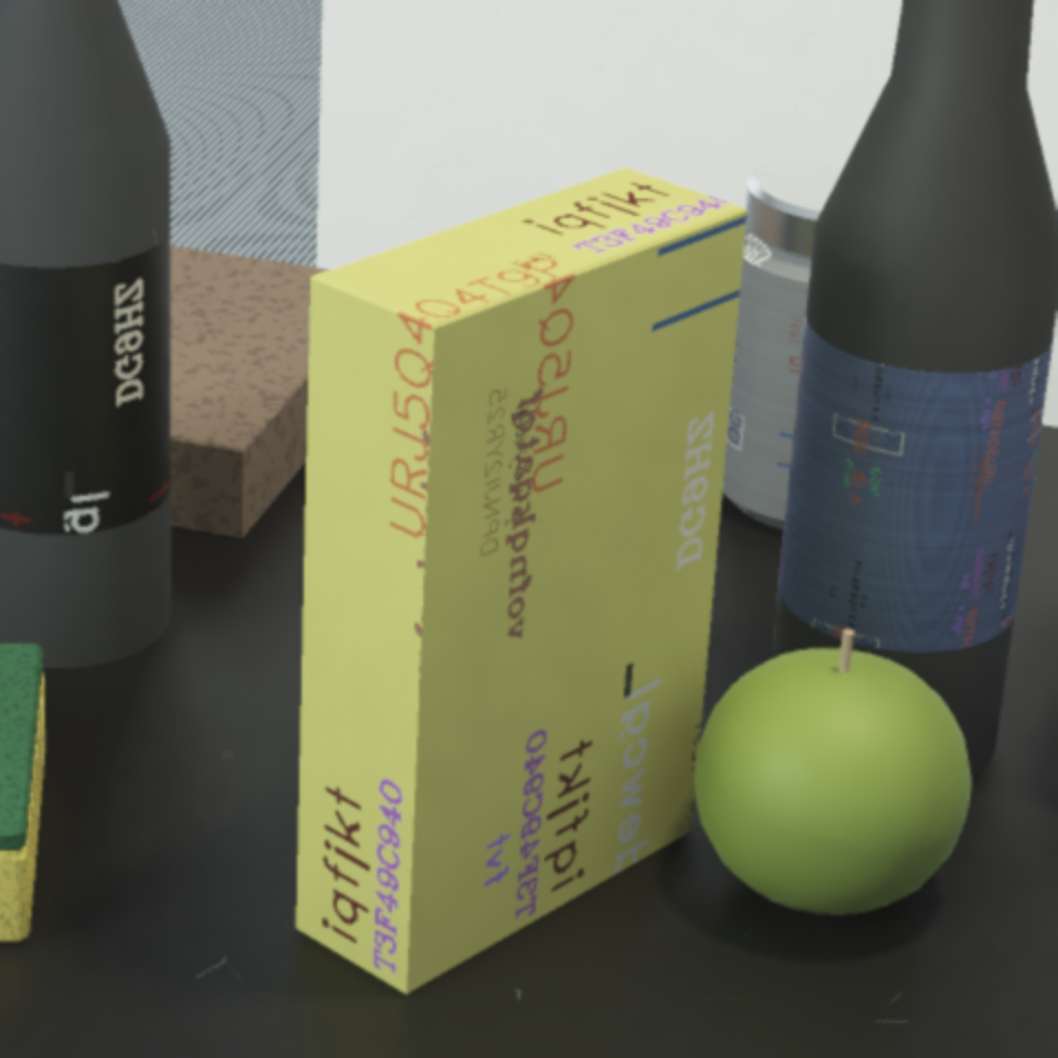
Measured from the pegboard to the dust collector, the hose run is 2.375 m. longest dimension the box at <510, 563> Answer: 0.17 m
